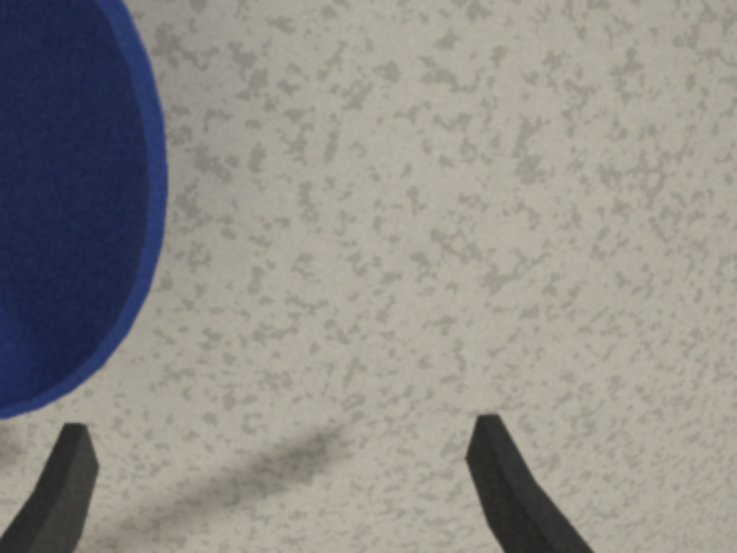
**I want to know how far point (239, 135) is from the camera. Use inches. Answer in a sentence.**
It's 4.6 in away.

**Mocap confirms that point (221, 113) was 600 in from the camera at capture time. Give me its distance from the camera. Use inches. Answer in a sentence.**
About 4.5 in, going by the photo. Is 600 in a typo?

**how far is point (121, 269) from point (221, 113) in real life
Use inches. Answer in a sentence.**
I get 1.5 in.

